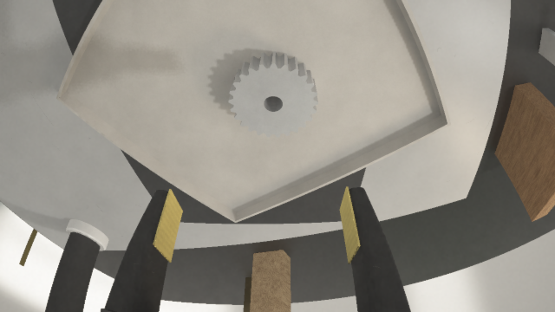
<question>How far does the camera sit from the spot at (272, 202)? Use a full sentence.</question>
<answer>The distance between the lens and the spot at (272, 202) is 26.2 centimeters.</answer>
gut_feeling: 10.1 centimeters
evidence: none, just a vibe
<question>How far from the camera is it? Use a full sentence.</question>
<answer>The distance from the camera to the spot at (272, 202) is 26.2 centimeters.</answer>
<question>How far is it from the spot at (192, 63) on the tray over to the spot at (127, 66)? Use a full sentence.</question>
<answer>The segment joining the spot at (192, 63) on the tray and the spot at (127, 66) has a length of 5.3 centimeters.</answer>
